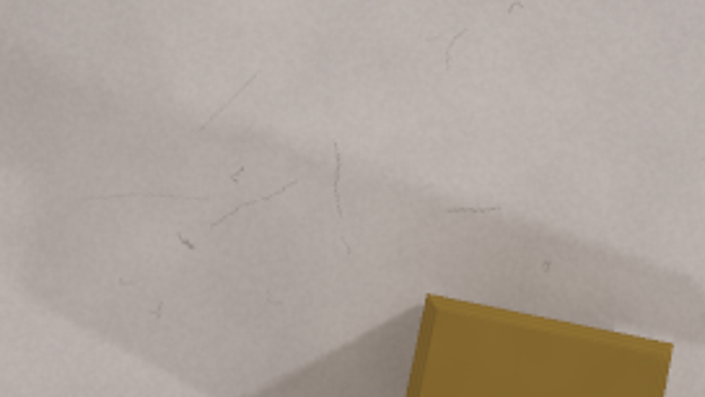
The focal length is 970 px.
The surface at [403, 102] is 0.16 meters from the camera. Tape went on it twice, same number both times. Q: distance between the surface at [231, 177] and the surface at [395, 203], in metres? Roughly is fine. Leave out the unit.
0.03
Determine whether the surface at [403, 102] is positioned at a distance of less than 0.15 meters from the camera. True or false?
False
